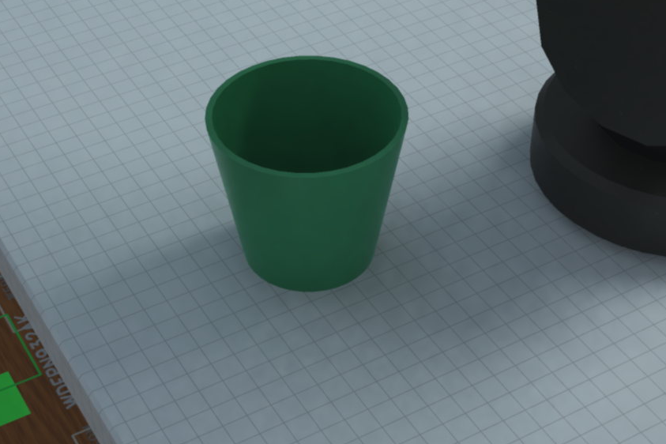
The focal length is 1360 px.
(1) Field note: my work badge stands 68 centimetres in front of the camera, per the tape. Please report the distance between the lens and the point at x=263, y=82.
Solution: roughly 61.8 centimetres
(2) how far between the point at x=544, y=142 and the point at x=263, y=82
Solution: roughly 13.8 centimetres
